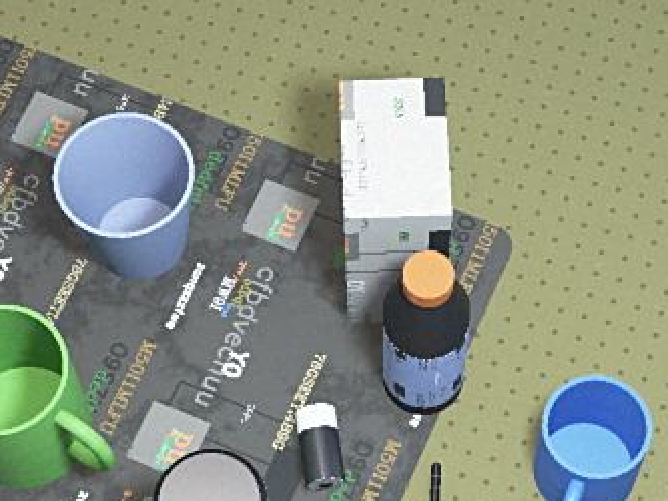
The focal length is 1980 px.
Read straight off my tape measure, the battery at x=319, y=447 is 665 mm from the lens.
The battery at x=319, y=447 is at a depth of 665 mm.
